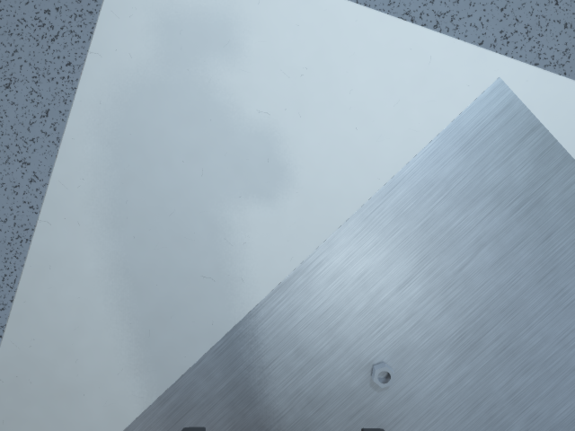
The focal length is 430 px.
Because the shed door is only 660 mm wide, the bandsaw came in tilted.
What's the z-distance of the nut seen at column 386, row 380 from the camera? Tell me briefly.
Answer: Looks like 421 mm.
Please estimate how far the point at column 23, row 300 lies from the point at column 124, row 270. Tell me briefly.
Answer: 107 mm
